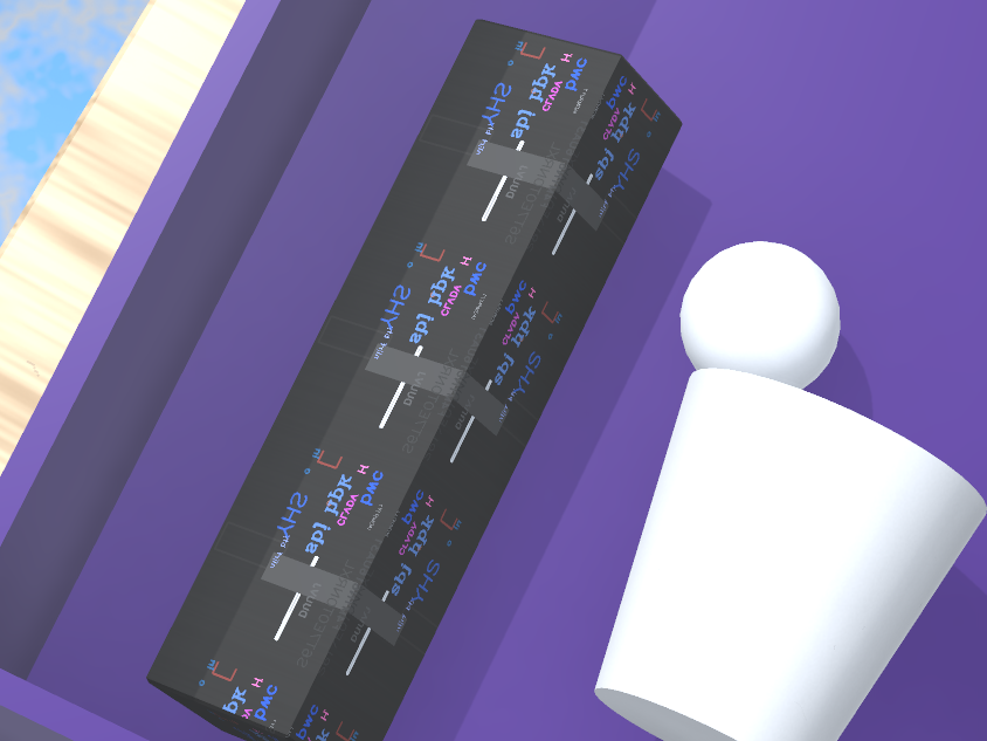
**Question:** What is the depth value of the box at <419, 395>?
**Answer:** about 36.6 in

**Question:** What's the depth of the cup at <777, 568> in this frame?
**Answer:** about 35.4 in

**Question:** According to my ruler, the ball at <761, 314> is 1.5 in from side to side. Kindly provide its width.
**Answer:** 1.5 in

